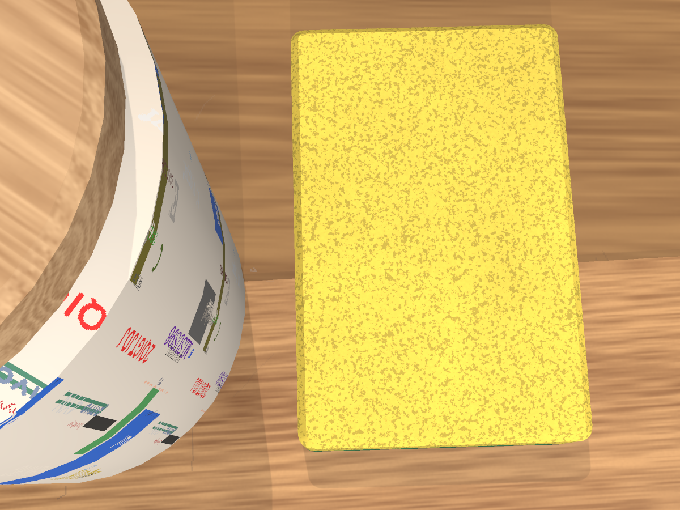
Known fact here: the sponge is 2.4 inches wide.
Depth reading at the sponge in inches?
That's 8.1 inches.

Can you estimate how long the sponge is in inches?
3.7 inches end to end.

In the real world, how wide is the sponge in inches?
From what you told me, 2.4 inches.

